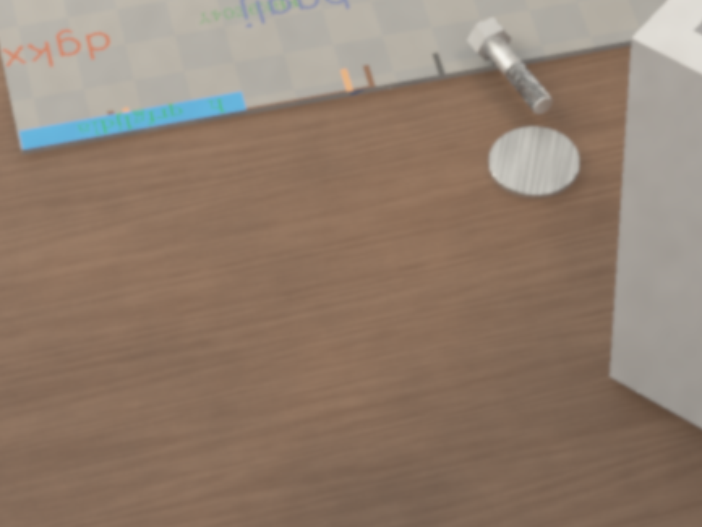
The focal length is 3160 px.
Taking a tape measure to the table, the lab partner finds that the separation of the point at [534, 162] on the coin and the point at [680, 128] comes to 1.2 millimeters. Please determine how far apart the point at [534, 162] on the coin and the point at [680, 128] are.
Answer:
It looks closer to 130 millimeters, so I'd double-check that 1.2 millimeters.
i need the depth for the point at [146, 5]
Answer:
859 millimeters
